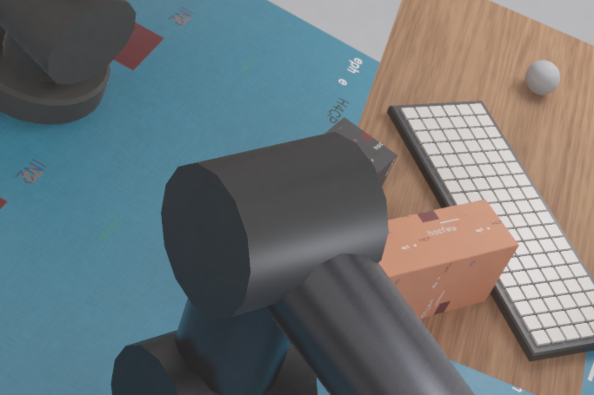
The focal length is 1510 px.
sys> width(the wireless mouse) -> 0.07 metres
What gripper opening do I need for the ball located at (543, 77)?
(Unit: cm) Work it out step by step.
Distance ≈ 184.7 cm
Edges: (530, 89), (554, 65)
Size in pixels = √((554 − 530)² + (89 − 65)²) = 34 px
Real size = distance × size in pixels / focal length = 184.7 × 34 / 1510 = 4.2 cm
